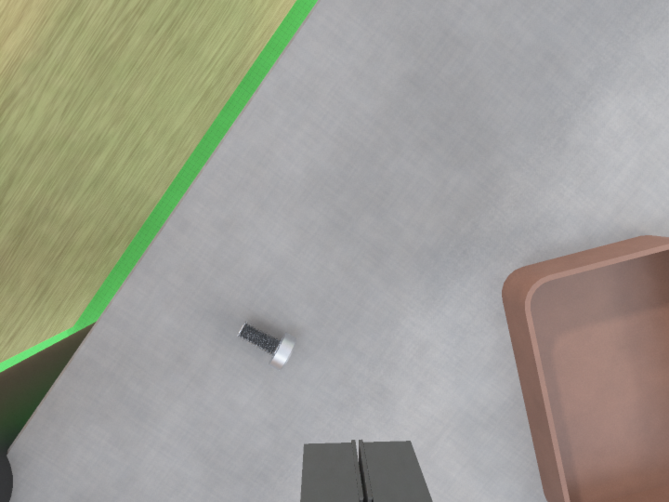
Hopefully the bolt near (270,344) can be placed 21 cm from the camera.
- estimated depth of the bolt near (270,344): 25.9 cm.
